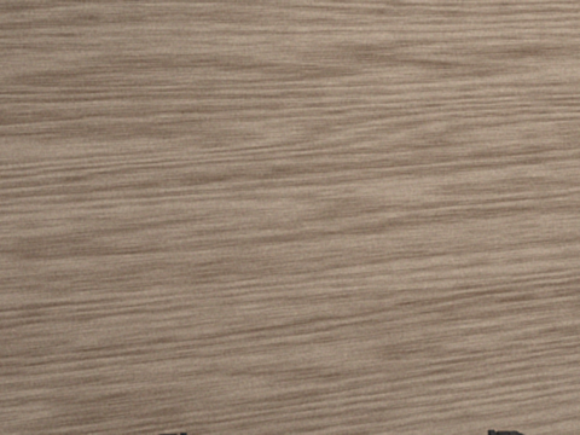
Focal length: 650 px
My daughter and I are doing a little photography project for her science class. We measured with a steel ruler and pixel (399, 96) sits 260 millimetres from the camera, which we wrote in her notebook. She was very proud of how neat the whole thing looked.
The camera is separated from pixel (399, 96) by 260 millimetres.
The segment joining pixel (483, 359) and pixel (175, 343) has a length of 115 millimetres.
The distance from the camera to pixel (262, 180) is 241 millimetres.
